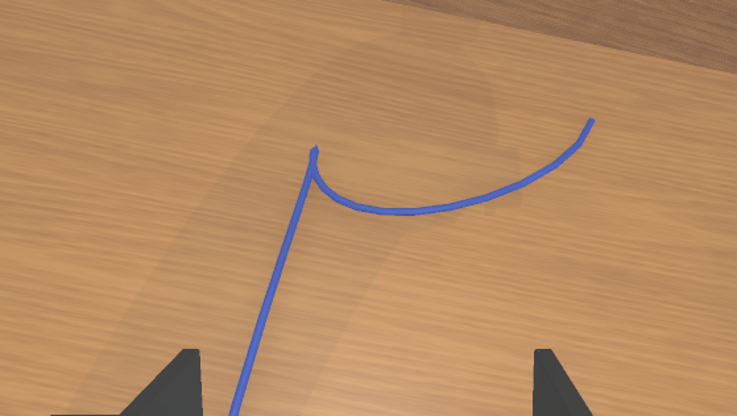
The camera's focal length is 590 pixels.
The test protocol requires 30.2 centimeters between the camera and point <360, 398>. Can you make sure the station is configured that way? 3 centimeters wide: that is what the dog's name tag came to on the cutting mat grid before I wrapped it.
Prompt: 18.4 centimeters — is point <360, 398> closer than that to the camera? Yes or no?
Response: No.

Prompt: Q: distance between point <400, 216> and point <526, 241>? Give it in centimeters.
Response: 7 centimeters.

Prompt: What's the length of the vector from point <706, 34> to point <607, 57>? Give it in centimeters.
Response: 154.7 centimeters.

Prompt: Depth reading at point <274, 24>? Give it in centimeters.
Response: 37.8 centimeters.

